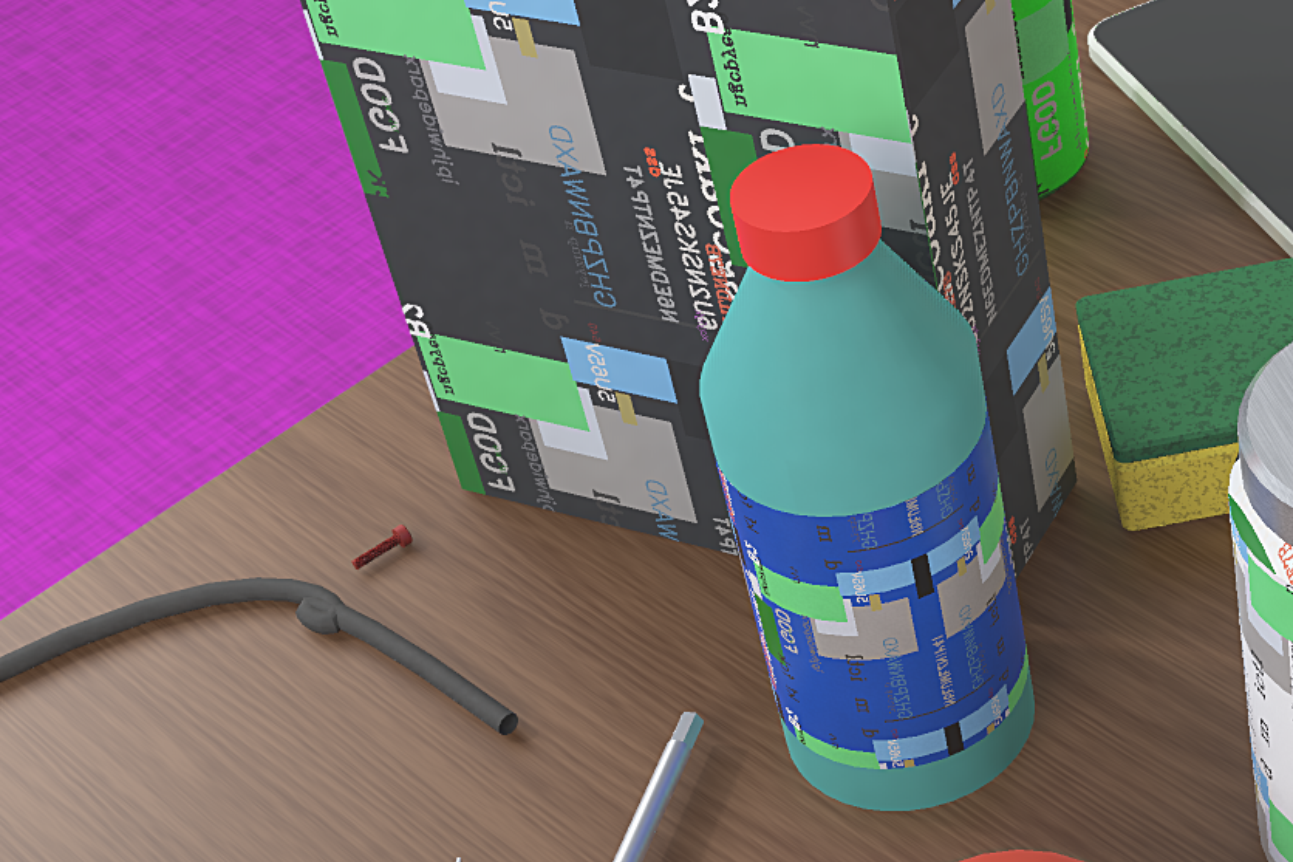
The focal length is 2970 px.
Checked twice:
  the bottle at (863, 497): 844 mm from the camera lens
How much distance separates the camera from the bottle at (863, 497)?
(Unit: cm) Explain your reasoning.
Distance from the camera = 84.4 cm, as given
There's nothing to calculate: the depth is 84.4 cm.
